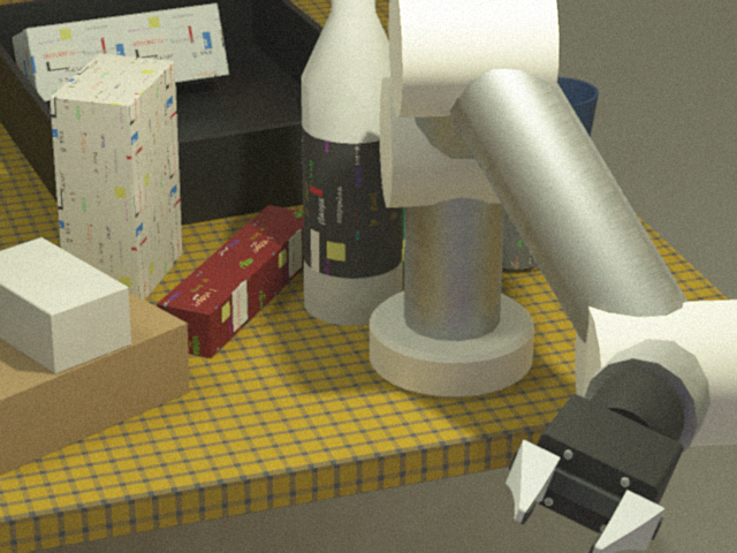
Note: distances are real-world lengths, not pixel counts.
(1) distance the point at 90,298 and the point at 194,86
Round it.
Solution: around 0.7 m
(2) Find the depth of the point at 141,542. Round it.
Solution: around 2.5 m
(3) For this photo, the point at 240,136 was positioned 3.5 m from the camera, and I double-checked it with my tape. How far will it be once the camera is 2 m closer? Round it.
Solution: 1.5 m
